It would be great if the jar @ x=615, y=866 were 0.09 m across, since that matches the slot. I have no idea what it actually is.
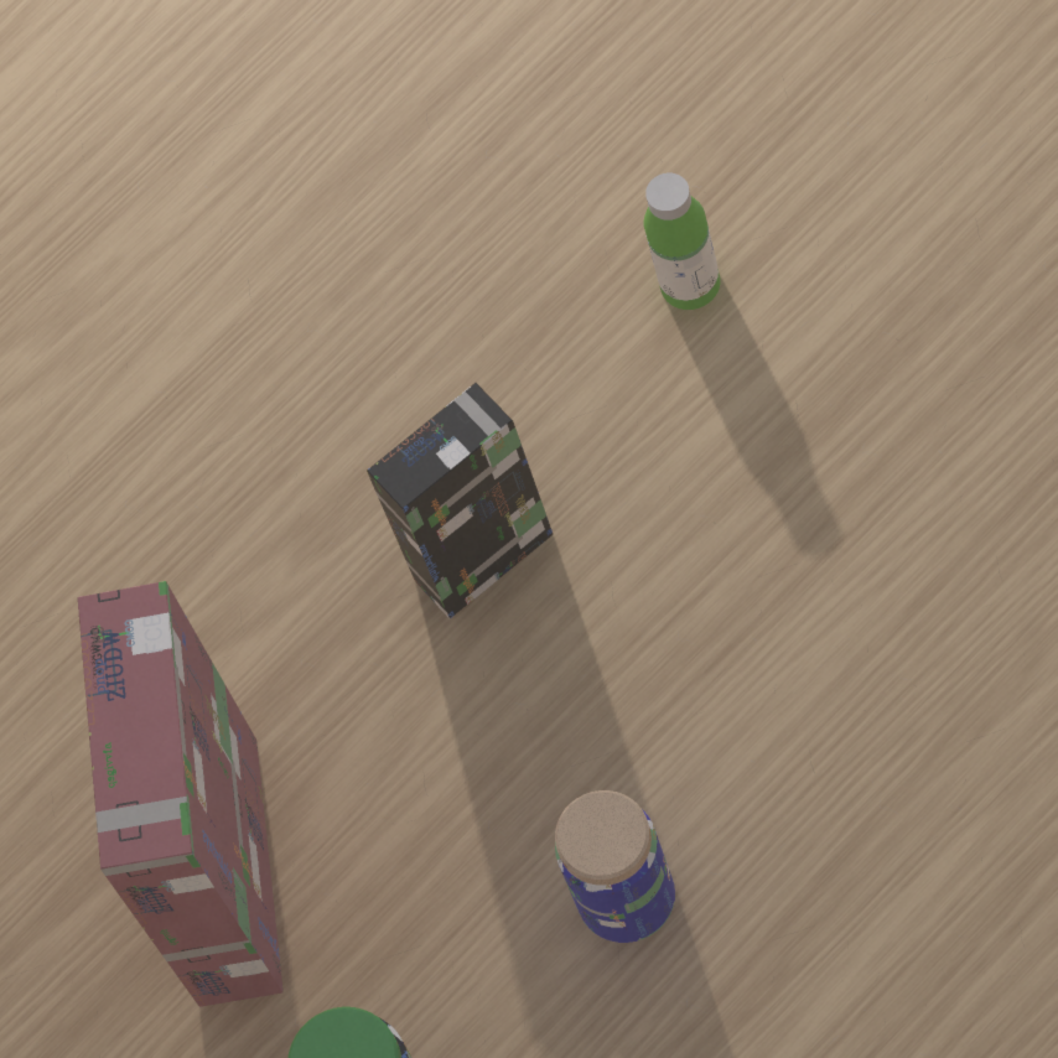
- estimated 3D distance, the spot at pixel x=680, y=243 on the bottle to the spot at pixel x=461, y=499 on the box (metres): 0.26
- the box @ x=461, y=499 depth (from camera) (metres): 2.72
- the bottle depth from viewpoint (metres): 2.81
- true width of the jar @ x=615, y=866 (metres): 0.06
